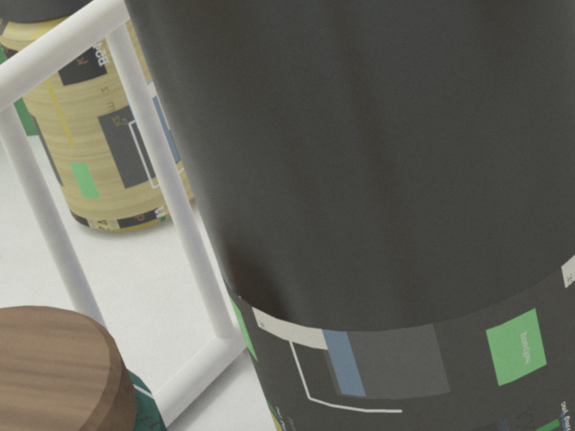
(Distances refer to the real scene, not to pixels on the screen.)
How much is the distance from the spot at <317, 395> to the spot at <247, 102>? About 2.8 inches, straight-line.
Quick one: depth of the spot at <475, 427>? Roughly 11 inches.
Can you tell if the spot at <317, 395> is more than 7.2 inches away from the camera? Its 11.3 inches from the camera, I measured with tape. yes
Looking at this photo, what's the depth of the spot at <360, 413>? The camera is 11.1 inches from the spot at <360, 413>.
